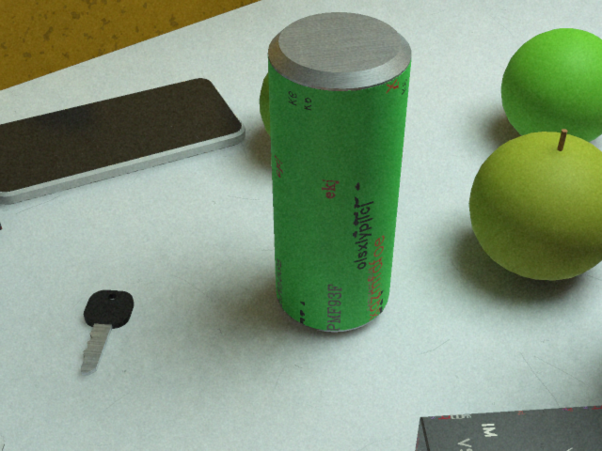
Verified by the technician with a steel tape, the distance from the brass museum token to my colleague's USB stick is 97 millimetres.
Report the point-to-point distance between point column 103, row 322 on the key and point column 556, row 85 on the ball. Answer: 259 millimetres
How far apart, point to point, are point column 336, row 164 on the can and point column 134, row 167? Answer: 186 millimetres
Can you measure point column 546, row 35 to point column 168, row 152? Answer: 217 millimetres
